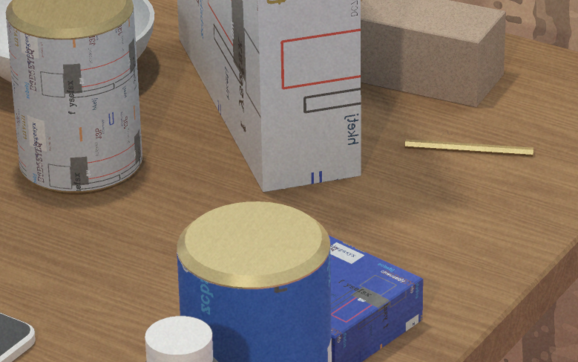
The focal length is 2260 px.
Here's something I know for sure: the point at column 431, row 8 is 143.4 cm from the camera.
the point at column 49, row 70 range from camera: 129.1 cm.
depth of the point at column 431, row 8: 143.4 cm.
